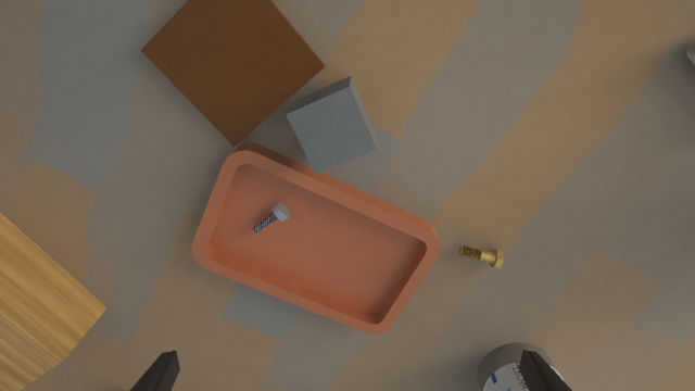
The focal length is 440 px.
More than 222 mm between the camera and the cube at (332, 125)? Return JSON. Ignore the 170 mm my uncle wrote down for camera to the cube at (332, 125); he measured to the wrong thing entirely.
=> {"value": false}
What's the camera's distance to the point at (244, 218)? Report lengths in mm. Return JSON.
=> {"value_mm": 235}
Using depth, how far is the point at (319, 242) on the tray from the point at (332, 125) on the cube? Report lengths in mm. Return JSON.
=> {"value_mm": 77}
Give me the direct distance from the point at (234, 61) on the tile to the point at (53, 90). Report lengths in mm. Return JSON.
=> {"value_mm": 92}
